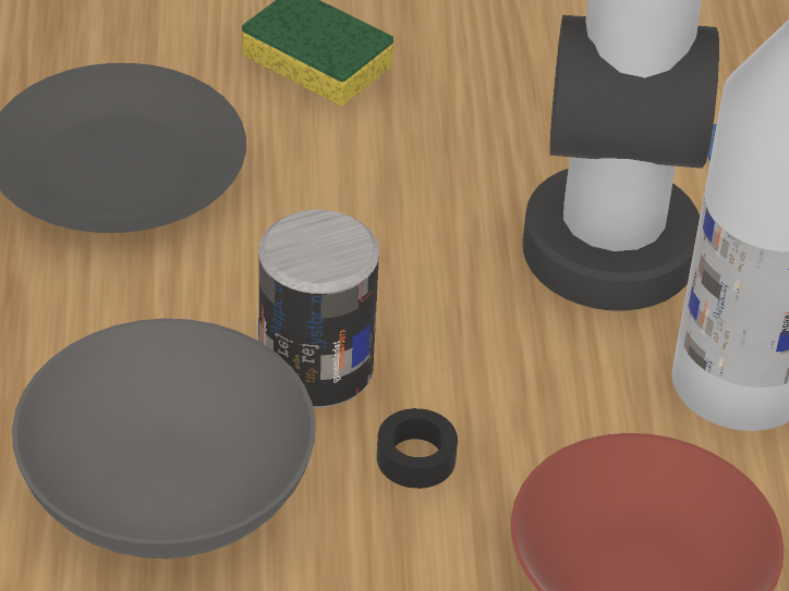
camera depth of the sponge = 1.67 m
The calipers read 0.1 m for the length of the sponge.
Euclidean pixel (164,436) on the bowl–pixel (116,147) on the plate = 0.27 m
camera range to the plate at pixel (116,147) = 1.57 m
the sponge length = 0.1 m
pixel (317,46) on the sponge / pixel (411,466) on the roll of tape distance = 0.39 m
